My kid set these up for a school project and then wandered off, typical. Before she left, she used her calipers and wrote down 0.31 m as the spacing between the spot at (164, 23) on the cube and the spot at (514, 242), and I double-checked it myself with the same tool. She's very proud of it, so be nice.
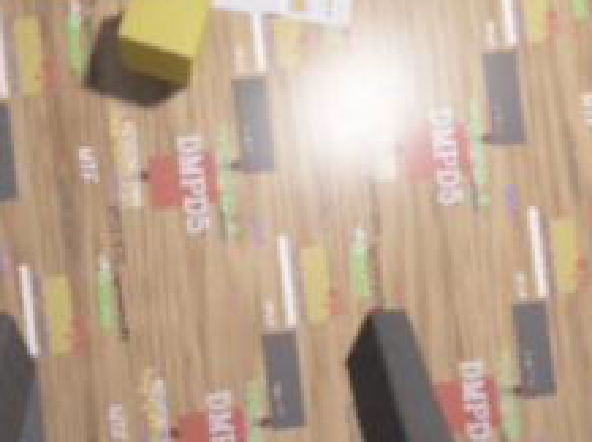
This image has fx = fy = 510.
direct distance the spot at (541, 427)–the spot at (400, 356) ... 0.34 m
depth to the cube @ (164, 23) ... 0.34 m
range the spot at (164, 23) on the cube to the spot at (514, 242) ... 0.31 m
